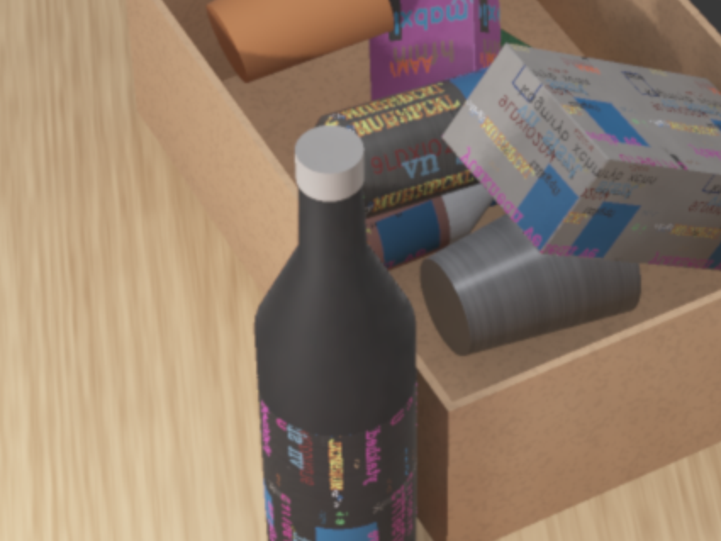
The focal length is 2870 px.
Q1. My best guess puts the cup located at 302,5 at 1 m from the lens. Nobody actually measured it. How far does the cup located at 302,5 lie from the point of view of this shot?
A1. Around 1.58 m

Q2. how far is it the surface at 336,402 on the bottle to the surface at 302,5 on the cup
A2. Around 0.33 m

